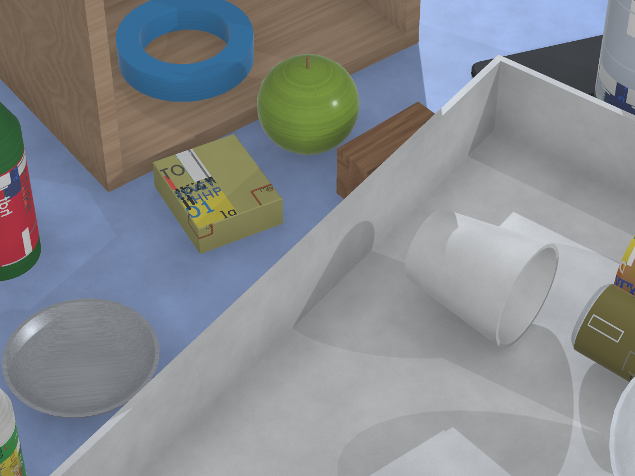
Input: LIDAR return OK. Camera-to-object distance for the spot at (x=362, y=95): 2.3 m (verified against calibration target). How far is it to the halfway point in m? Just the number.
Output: 1.15
